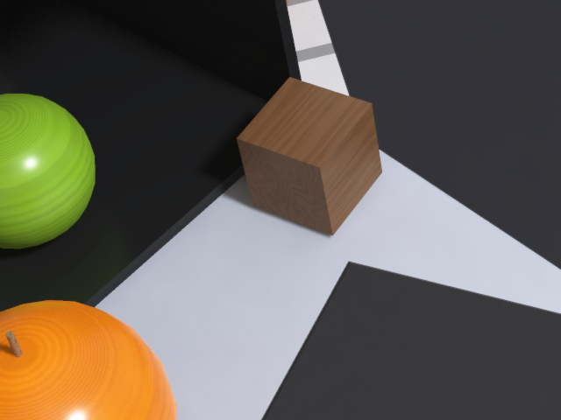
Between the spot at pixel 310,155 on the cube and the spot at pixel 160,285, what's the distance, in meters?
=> 0.079 m
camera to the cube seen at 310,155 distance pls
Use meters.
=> 0.589 m
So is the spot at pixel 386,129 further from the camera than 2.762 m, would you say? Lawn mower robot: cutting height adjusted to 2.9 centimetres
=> no
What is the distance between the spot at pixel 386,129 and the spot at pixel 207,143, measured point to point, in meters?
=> 0.959 m
